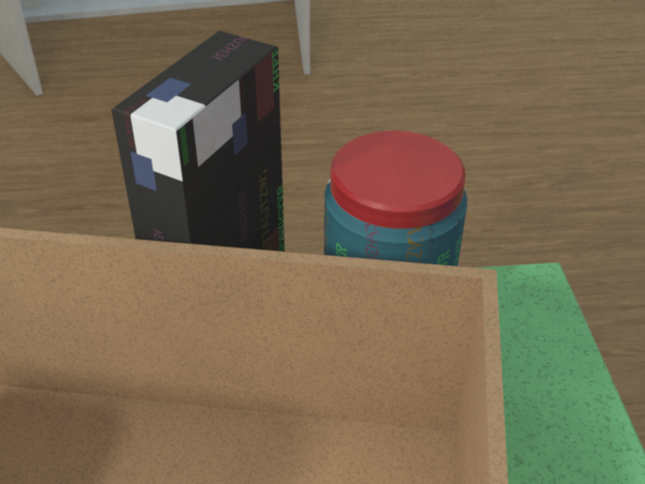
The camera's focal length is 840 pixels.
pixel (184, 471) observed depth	0.442 metres
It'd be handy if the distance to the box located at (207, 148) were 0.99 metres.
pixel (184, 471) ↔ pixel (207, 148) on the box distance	0.173 metres
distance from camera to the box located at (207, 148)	0.394 metres
